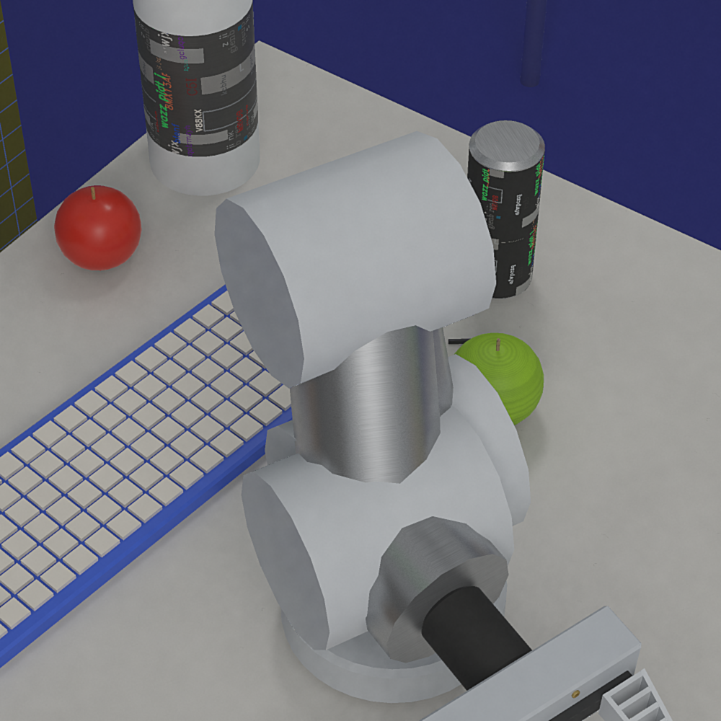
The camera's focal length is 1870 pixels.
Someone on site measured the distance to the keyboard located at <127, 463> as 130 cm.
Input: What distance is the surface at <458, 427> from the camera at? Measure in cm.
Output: 108.1
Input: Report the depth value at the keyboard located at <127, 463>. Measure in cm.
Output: 130
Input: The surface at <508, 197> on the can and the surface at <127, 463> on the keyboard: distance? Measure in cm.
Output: 33.2
